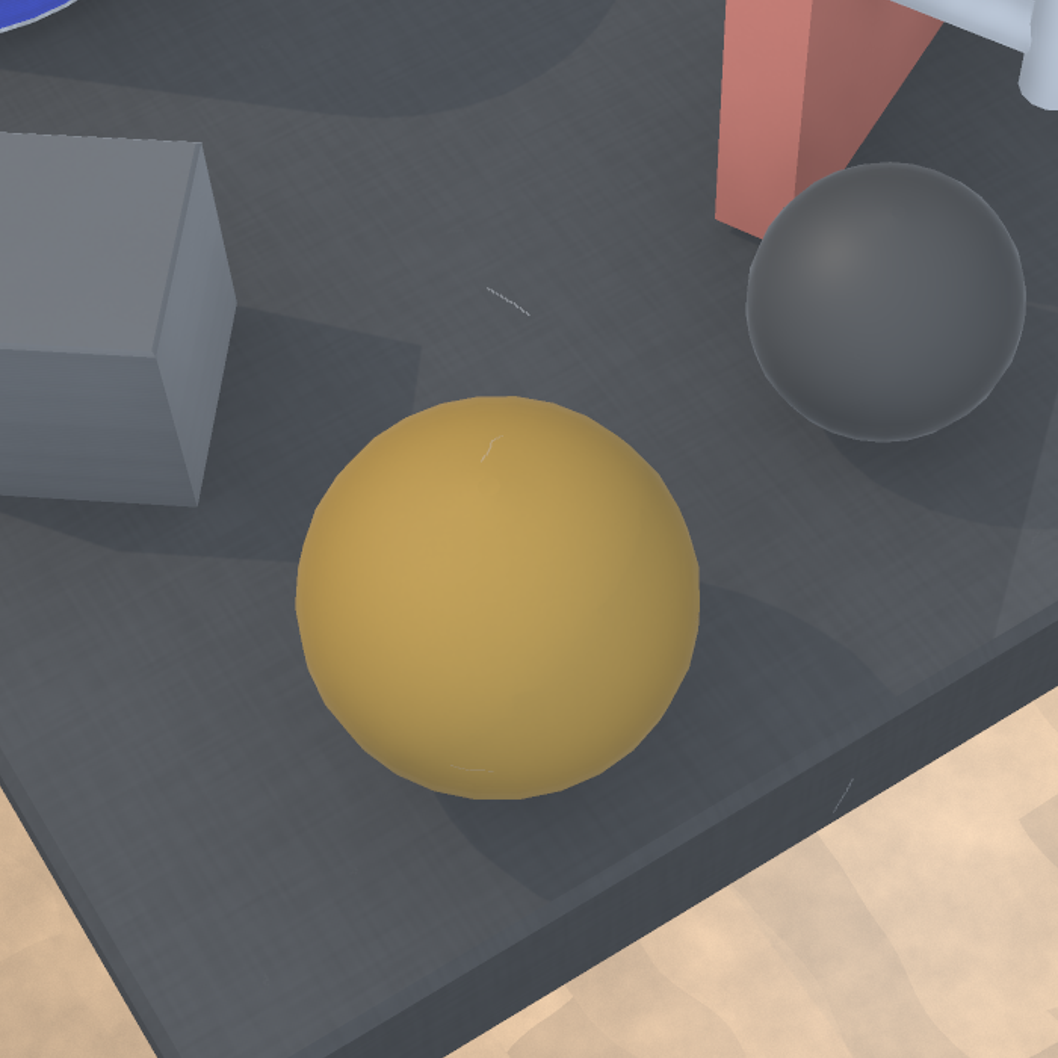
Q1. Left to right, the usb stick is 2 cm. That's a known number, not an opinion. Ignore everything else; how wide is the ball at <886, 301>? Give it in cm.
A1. 4.1 cm

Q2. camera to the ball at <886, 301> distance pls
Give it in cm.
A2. 35.3 cm

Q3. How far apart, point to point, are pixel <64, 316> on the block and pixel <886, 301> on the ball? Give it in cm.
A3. 12 cm

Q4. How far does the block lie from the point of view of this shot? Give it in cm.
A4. 35.2 cm

